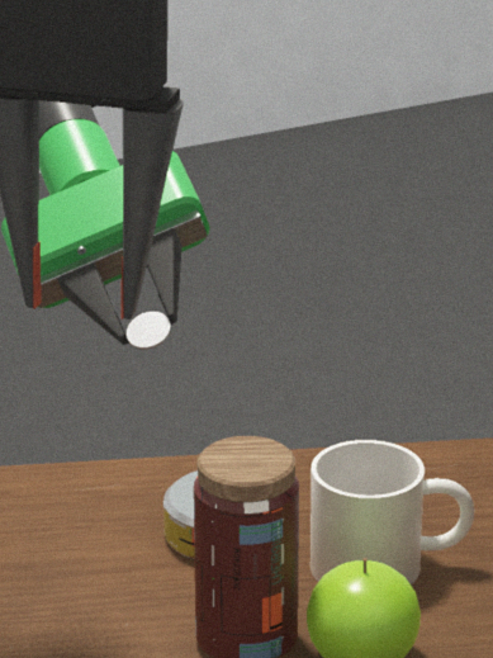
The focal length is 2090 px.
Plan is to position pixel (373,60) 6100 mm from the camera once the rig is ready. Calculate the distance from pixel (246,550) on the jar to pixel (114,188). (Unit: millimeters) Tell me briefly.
268 mm
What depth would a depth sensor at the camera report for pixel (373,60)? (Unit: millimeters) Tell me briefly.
Its depth is about 4428 mm.
